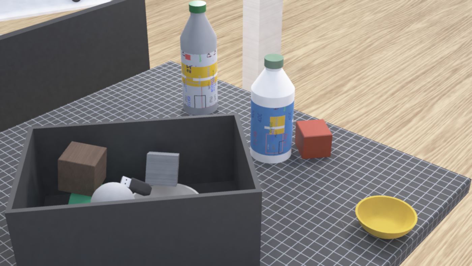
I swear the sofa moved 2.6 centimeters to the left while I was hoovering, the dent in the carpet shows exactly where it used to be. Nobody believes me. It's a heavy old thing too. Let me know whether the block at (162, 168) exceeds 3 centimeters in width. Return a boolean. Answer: true
